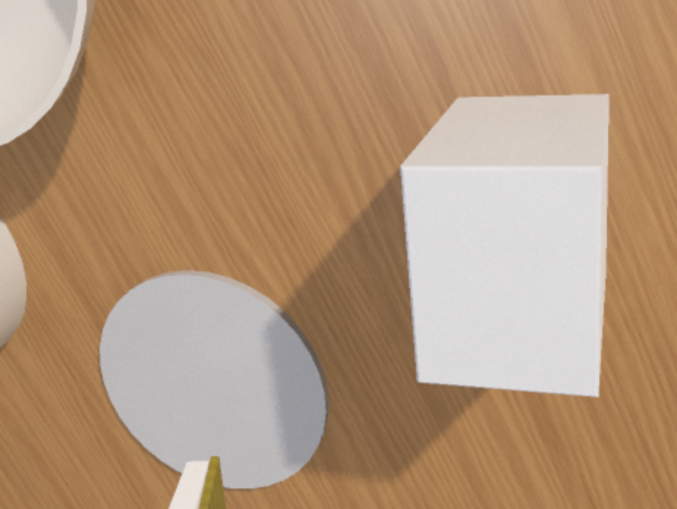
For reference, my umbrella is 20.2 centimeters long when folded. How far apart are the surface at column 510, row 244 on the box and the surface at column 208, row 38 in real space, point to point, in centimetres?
About 14.1 cm apart.
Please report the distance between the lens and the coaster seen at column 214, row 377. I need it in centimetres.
Estimated at 33 cm.
